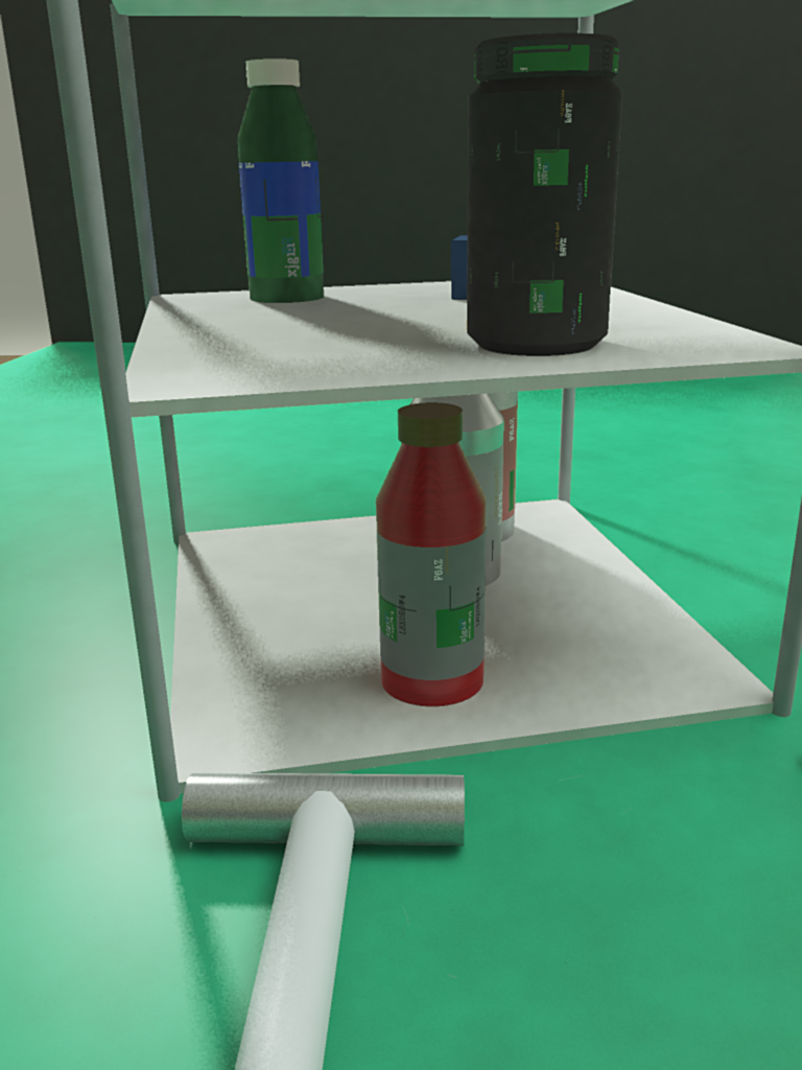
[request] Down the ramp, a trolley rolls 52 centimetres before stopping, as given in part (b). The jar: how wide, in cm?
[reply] 6
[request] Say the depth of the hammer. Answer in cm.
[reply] 33
